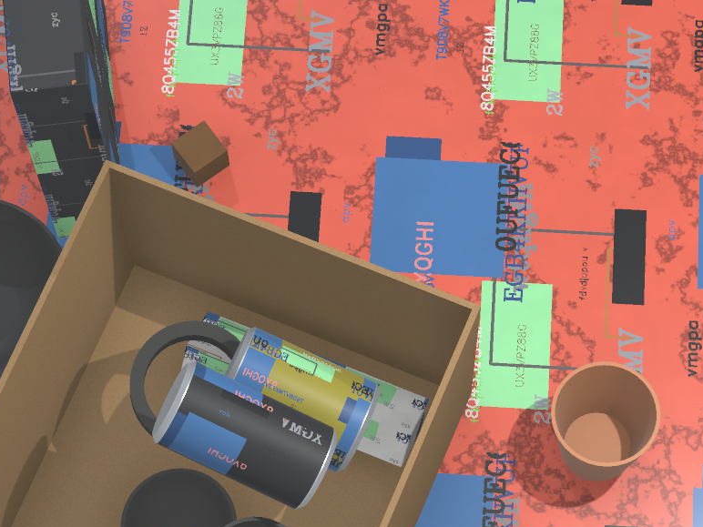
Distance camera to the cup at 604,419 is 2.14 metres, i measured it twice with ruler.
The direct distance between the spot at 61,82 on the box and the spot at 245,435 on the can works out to 0.29 metres.
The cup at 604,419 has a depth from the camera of 2.14 metres.
